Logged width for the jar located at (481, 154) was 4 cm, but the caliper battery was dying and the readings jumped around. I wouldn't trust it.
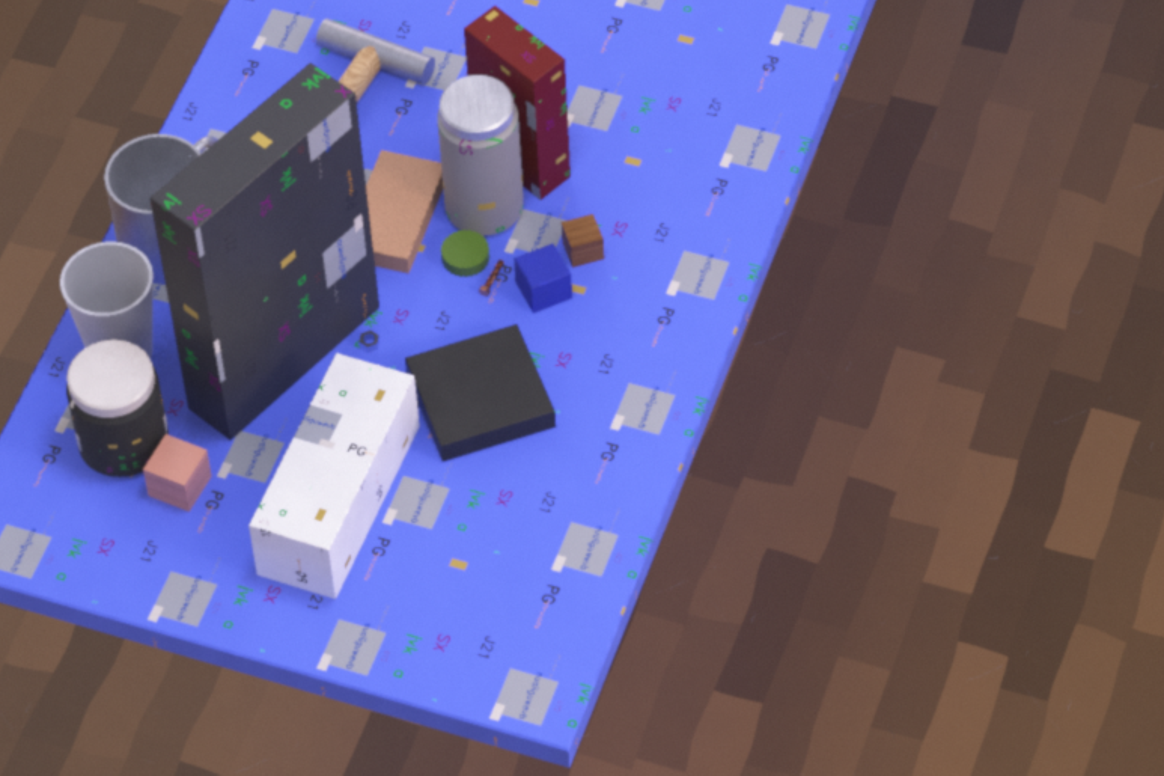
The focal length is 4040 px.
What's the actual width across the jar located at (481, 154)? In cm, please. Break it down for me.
Depth: about 350.1 cm
Edge pixels: (441, 158), (519, 151)
Size in the image = sqrt((519 - 441)^2 + (158 - 151)^2) = 78 px
Real size = depth * size in the image / focal length = 350.1 * 78 / 4040 = 6.8 cm
